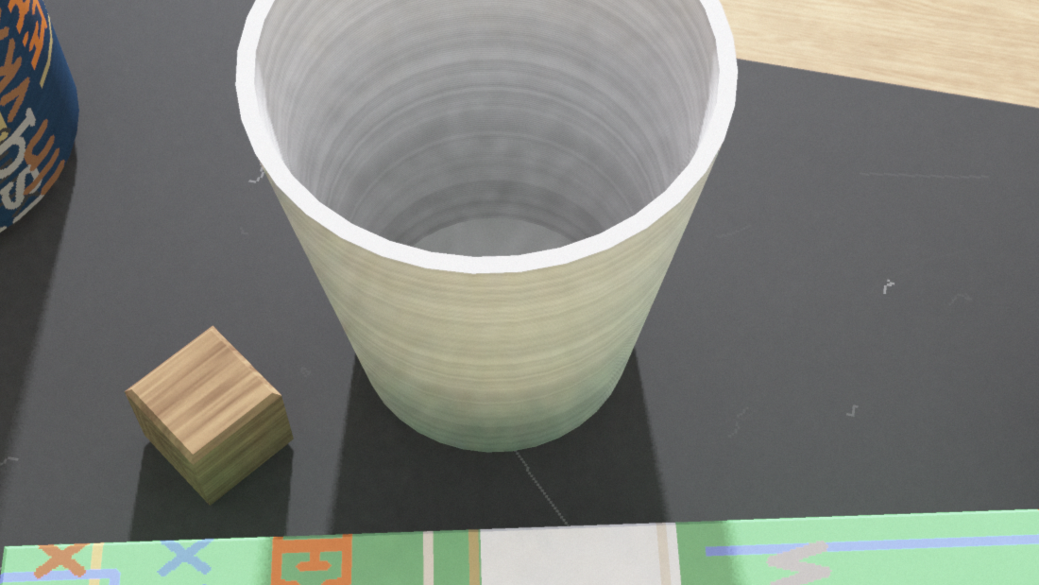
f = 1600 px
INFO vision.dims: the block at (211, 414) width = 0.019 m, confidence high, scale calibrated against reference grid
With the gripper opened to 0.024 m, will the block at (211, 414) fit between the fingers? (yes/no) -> yes
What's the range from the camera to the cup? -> 0.256 m
